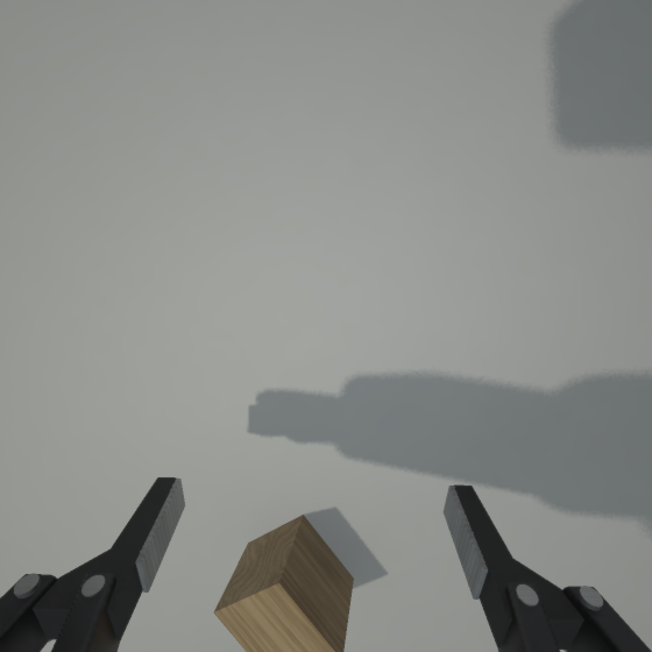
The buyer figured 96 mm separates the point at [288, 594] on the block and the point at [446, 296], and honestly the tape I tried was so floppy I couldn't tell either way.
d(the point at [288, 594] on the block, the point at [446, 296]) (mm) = 115
